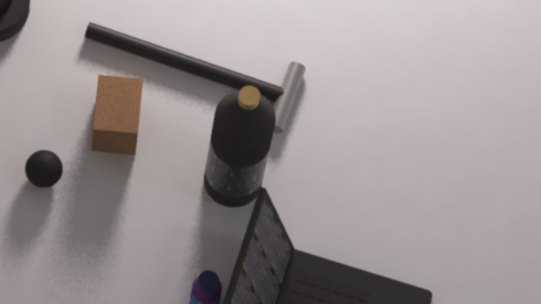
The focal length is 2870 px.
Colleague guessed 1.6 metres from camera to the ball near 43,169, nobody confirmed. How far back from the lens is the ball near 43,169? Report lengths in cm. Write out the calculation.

Actual size: about 5.4 cm
Edge pixels: (25, 169), (62, 169)
Apparent size = 62 - 25 = 37 px
Distance from the camera = focal length * actual size / apparent size = 2870 * 5.4 / 37 = 418.9 cm
